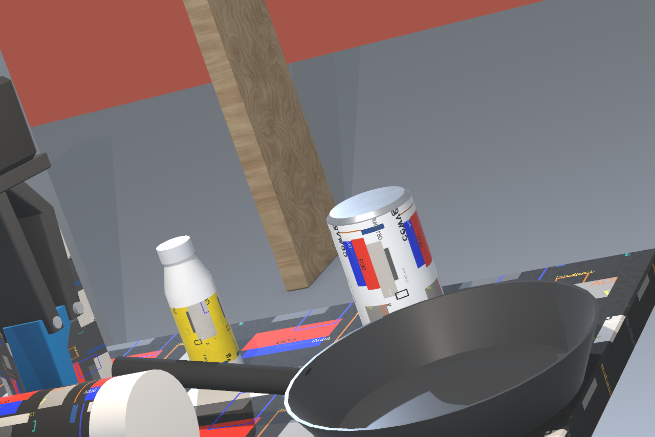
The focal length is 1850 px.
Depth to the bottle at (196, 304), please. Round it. 5 feet.
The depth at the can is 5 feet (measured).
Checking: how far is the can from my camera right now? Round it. 5 feet.
